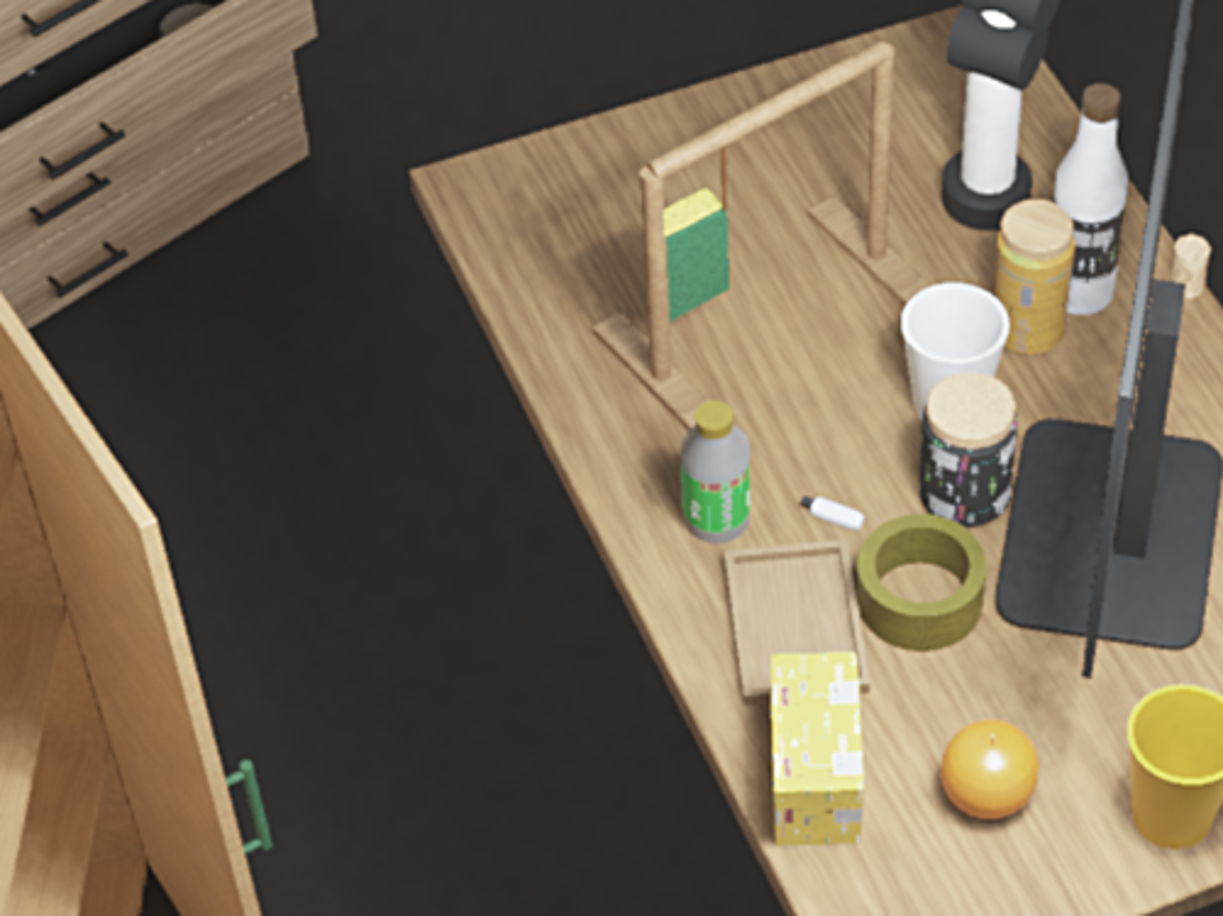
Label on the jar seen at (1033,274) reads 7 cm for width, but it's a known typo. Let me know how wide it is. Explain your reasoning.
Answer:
Depth: about 251.3 cm
Edges: (997, 274), (1070, 279)
Size in the image = sqrt((1070 - 997)^2 + (279 - 274)^2) = 73 px
Focal length: about 2990 px
True size = depth * size in the image / focal length = 251.3 * 73 / 2990 = 6.1 cm
